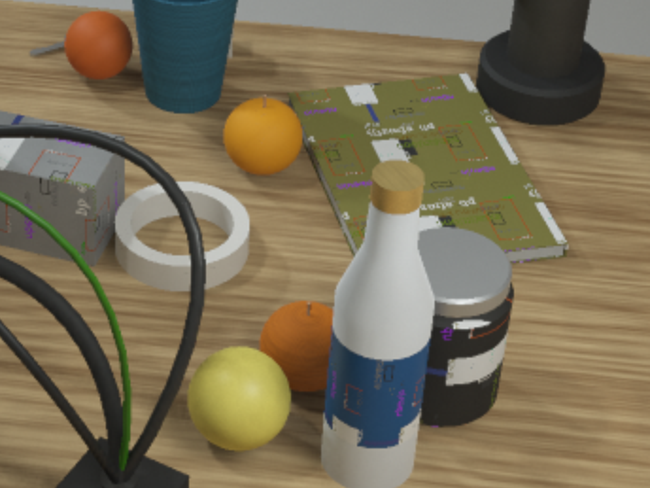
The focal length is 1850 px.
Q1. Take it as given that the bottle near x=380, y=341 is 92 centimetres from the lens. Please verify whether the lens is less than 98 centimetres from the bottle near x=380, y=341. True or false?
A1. true

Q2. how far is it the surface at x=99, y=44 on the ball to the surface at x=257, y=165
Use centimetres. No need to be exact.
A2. 15 centimetres

